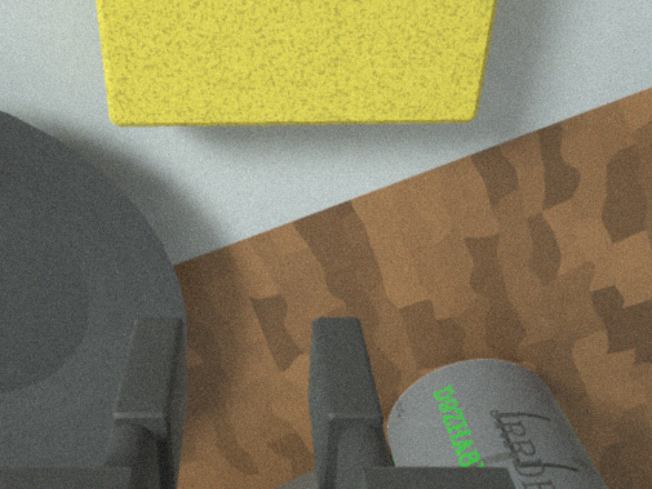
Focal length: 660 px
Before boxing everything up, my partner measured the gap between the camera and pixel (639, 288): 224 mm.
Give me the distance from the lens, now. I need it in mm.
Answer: 224 mm
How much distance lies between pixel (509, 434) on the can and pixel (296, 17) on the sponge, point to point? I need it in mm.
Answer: 133 mm
